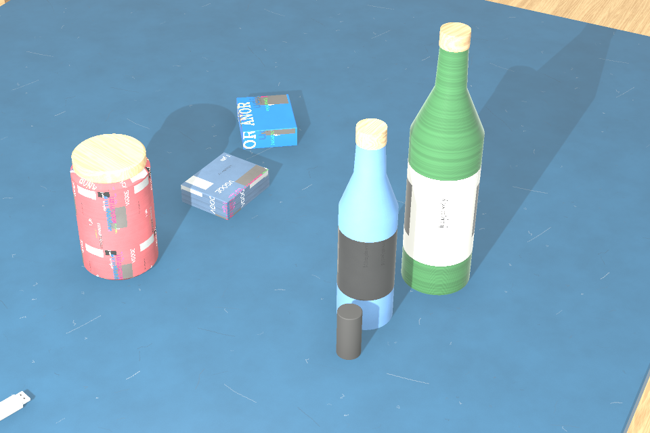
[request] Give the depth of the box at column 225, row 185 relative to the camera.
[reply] 140 cm
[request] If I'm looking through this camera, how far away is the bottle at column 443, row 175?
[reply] 118.9 cm
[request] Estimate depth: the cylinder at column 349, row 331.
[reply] 117.2 cm
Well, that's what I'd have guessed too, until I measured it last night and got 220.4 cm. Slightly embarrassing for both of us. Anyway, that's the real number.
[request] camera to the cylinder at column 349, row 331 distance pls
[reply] 220.4 cm
